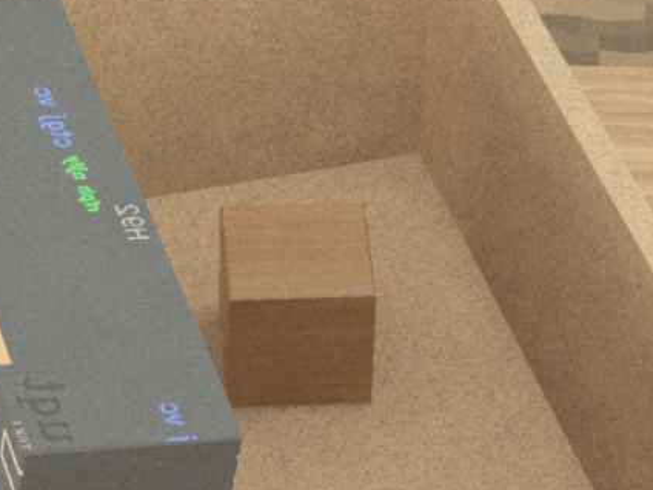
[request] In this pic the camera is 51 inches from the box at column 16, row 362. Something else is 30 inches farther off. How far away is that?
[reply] 81 inches
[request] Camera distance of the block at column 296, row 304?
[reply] 62 inches
